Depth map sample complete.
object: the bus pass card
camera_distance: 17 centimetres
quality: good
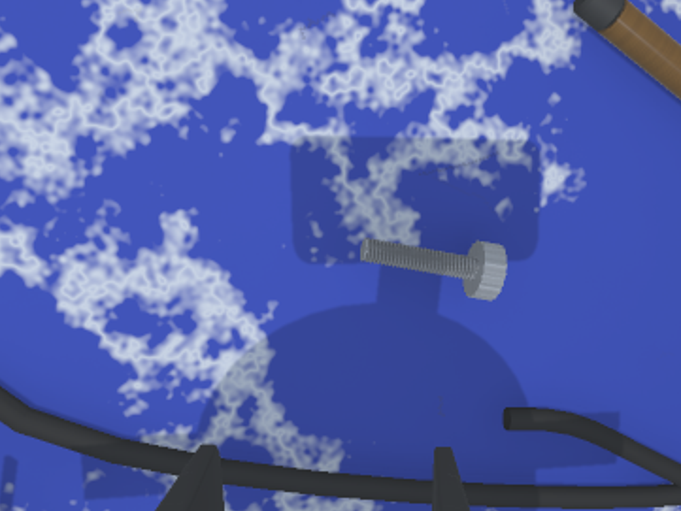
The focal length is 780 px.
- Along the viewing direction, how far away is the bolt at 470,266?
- roughly 19.1 centimetres
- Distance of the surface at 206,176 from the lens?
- roughly 18.6 centimetres
